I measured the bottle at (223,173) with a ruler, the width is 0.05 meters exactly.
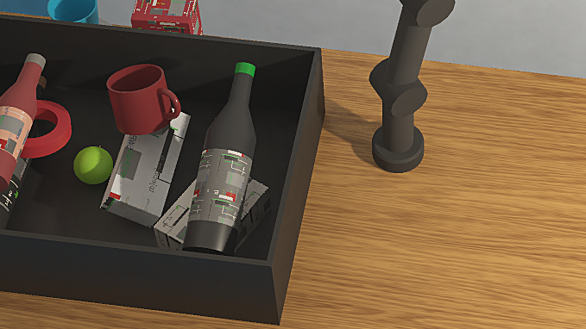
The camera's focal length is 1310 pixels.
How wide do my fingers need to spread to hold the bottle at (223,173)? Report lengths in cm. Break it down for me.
Real size = 5.0 cm (as stated)
Answer: 5.0 cm
